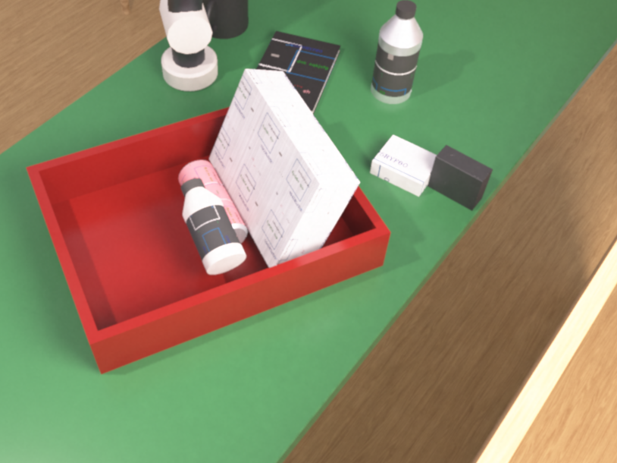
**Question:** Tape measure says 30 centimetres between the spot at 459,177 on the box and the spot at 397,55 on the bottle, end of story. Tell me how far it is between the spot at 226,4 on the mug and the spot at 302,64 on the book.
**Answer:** 21.5 centimetres

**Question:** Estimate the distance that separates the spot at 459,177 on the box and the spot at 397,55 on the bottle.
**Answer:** 30 centimetres

